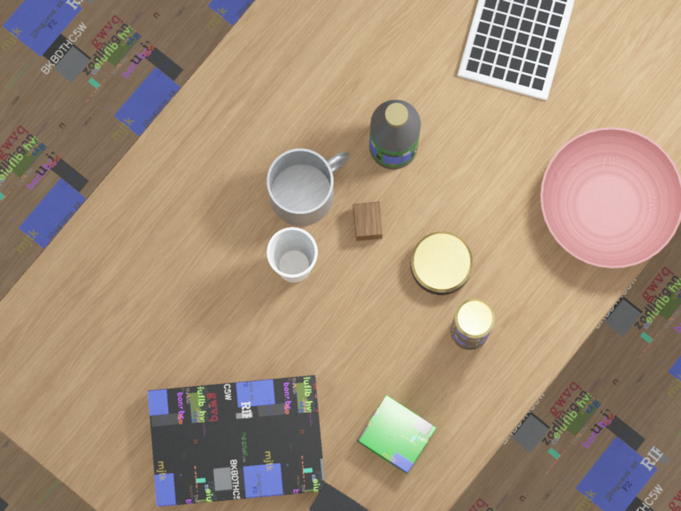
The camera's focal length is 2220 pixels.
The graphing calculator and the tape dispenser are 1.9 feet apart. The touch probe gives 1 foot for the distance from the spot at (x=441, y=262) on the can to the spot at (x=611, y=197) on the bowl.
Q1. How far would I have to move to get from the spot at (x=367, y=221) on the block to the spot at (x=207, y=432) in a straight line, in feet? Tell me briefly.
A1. 1.4 feet

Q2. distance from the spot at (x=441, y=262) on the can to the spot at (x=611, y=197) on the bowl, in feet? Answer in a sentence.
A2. I get 1 foot.

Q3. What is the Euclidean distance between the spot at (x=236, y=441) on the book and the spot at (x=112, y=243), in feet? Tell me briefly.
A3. 1.3 feet

